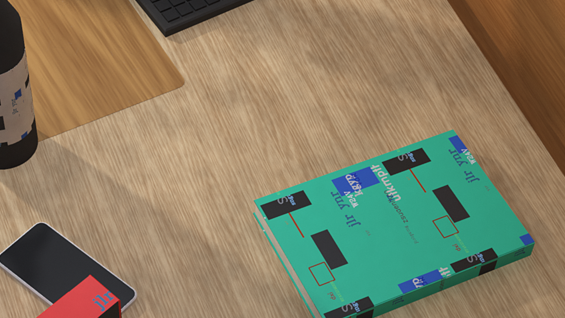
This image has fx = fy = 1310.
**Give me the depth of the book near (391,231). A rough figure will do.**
Roughly 1.4 m

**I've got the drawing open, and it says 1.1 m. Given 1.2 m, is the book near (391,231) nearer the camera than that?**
Yes

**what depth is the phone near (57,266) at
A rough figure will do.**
Roughly 1.1 m

